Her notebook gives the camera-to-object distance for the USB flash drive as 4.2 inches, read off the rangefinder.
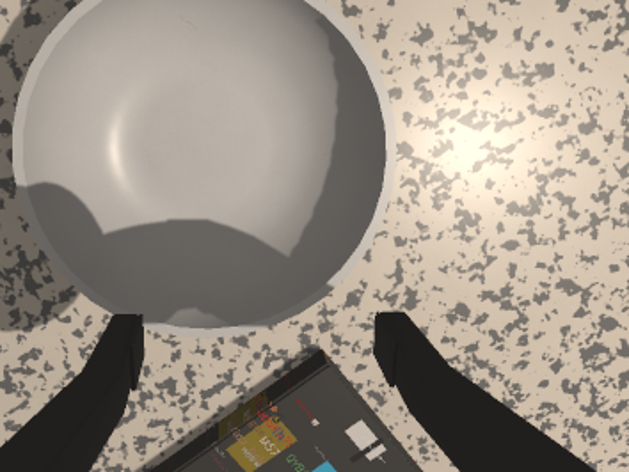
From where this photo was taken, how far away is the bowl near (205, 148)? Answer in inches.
7.2 inches

